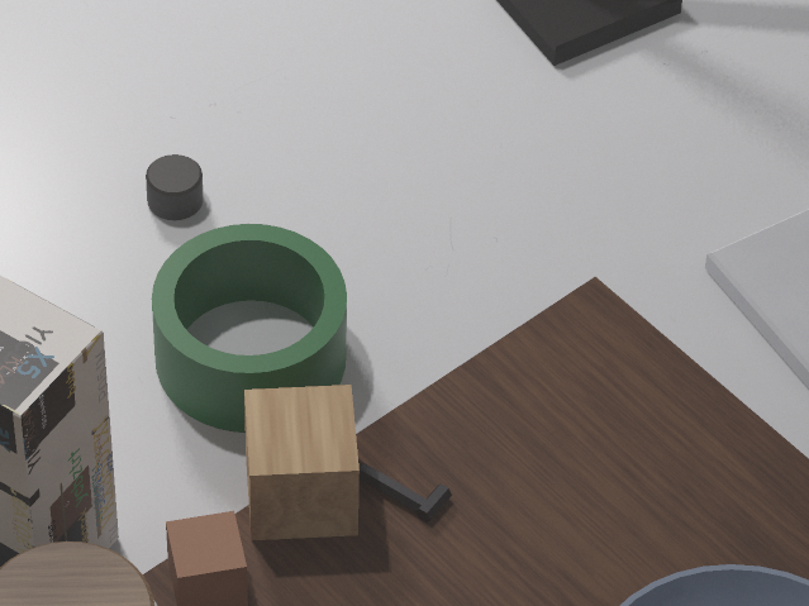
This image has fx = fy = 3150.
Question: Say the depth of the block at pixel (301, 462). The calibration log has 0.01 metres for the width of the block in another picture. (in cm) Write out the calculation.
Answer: Physical span ≈ 5.3 cm
Opposite edges: (247, 465), (357, 459)
Span in the image = √((357 - 247)² + (465 - 459)²) = 110 px
Distance = focal length × physical span / span in the image = 3150 × 5.3 / 110 = 151.8 cm
